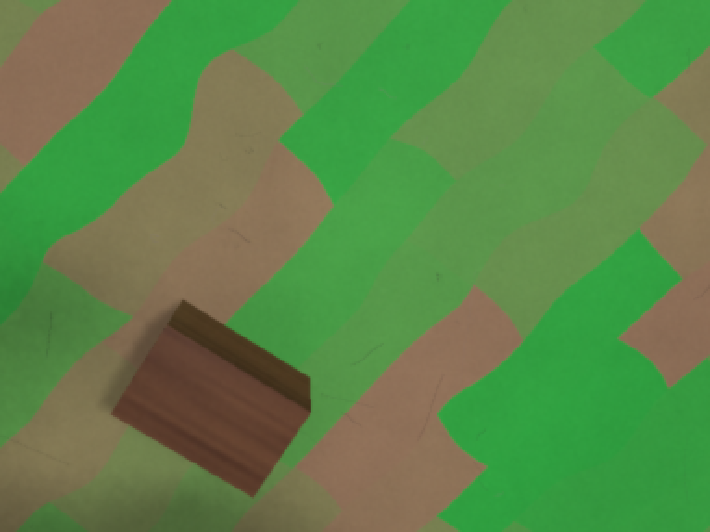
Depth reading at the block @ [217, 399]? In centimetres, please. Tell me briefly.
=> It's about 21.6 cm away.
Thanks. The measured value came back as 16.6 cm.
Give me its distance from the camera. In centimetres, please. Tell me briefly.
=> No need to estimate: it's 16.6 cm.
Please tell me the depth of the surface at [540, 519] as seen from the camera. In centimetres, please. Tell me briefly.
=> It's 19.9 cm away.
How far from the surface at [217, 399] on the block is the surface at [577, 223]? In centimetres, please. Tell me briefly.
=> Straight line: 8.5 cm.
